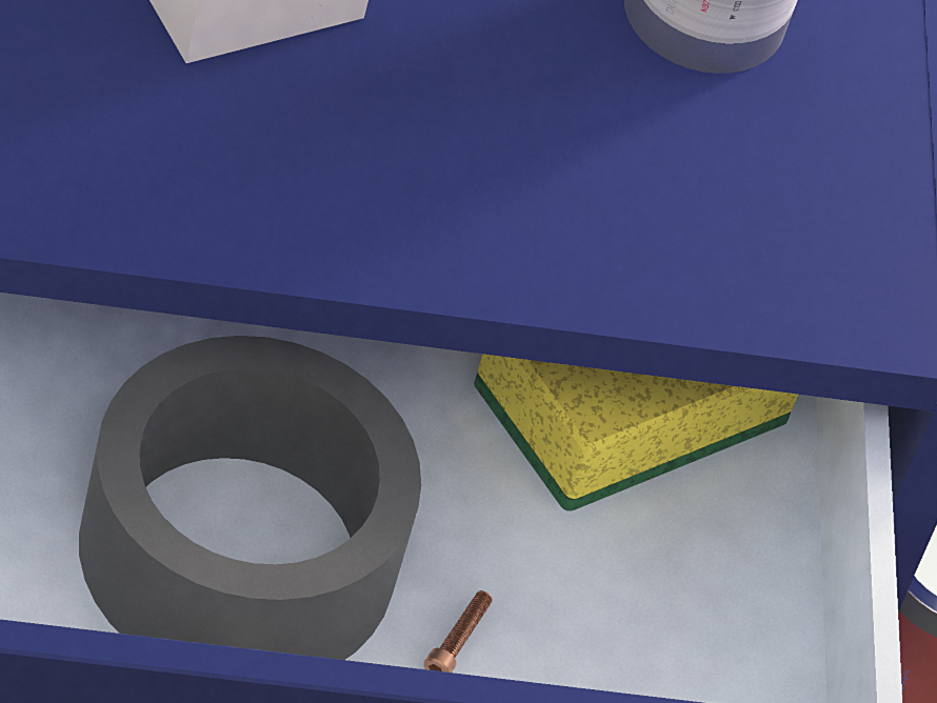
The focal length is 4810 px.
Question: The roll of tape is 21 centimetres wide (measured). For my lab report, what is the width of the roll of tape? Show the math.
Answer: Physical span = 21.0 cm (from the question)
No estimate is needed, so the answer is 21.0 cm.
